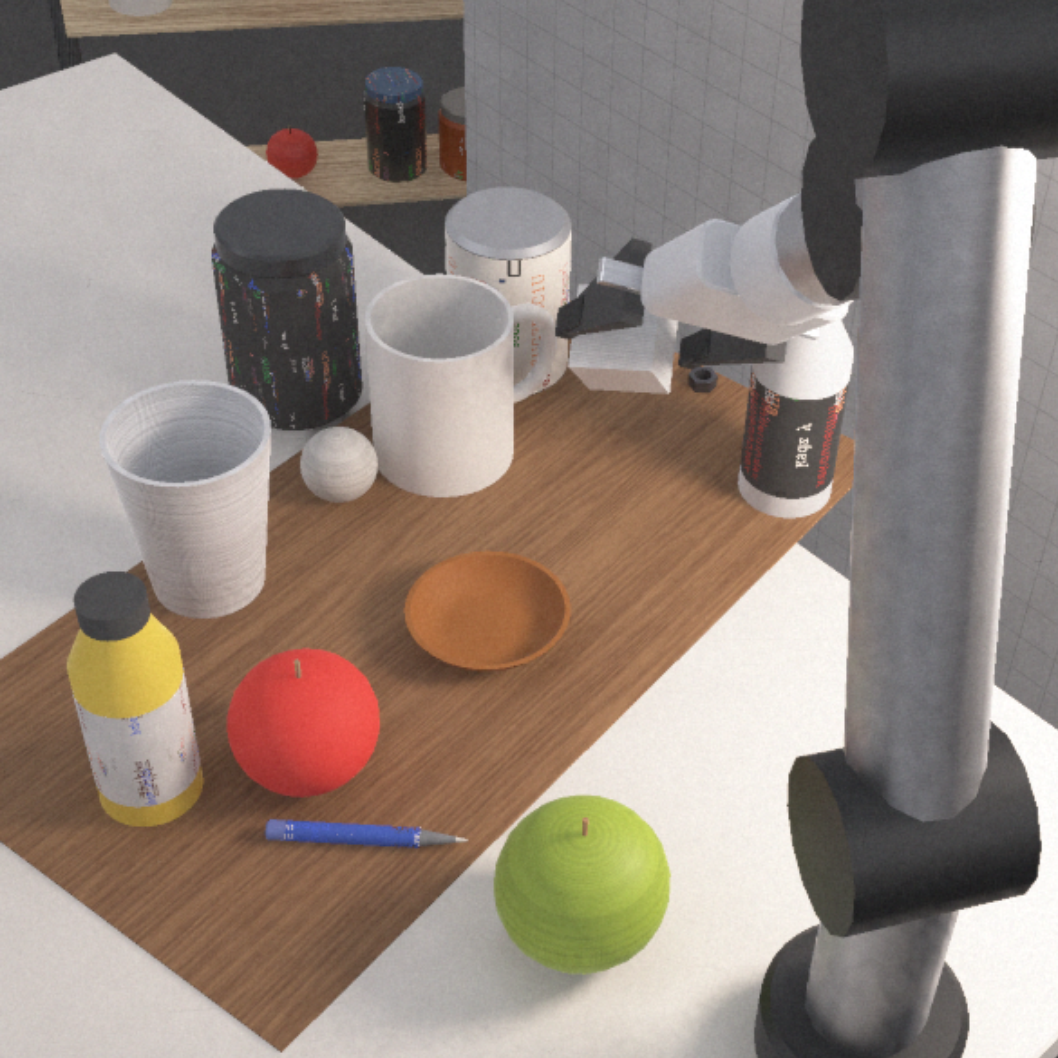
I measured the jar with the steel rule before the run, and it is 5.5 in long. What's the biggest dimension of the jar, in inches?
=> 5.5 in
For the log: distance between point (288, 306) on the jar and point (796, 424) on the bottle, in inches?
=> roughly 11.4 in
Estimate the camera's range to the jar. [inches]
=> roughly 38.5 in
